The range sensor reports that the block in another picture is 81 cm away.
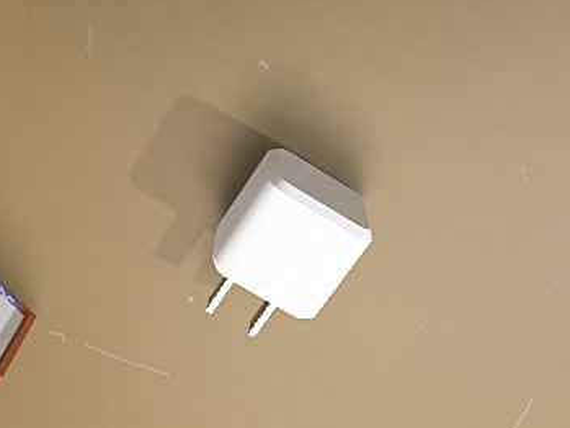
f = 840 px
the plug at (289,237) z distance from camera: 19.6 cm
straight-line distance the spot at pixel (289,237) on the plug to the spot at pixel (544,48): 7.9 cm
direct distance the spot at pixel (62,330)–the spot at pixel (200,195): 5.7 cm
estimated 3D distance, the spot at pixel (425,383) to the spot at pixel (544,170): 7 cm
